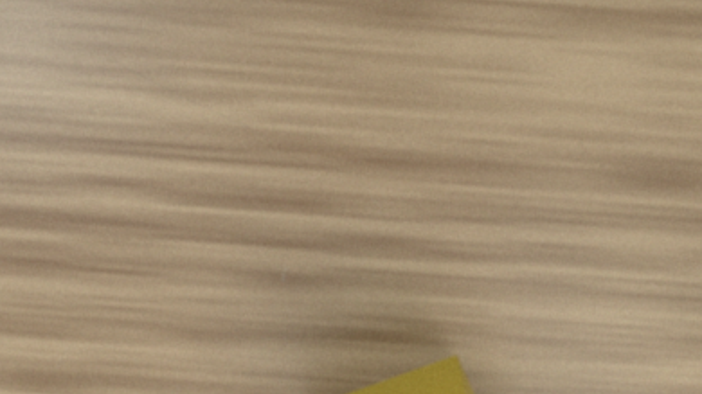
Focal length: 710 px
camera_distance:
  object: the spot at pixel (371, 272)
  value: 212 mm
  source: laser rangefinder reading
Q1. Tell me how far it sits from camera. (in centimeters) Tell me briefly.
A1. Depth: 21.2 cm.

